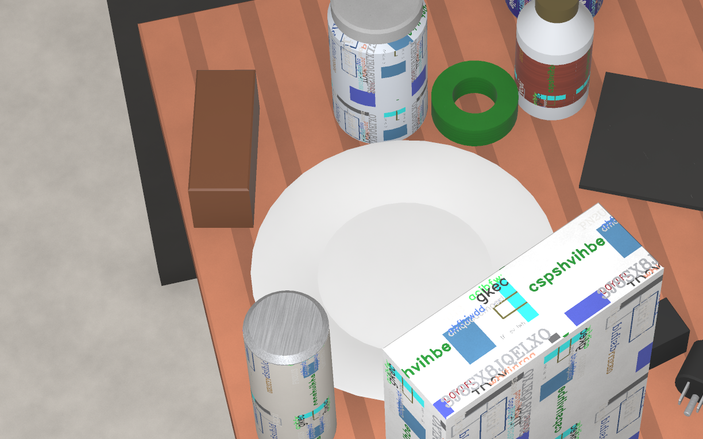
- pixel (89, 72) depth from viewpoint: 2.71 m
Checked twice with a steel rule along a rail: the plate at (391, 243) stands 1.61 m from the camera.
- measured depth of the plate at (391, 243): 1.61 m
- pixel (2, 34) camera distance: 2.76 m
